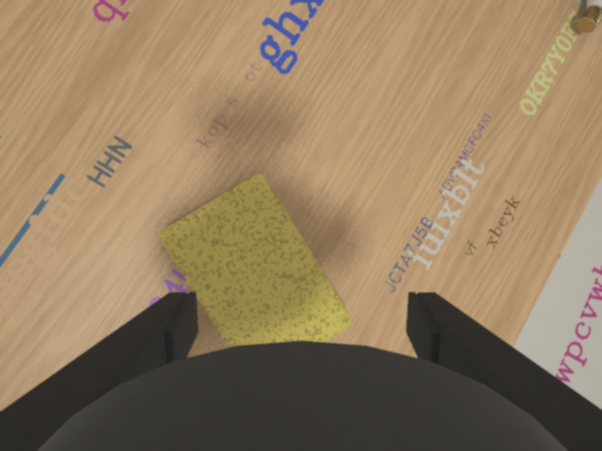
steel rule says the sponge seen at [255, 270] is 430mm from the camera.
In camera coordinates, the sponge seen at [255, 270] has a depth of 430mm.
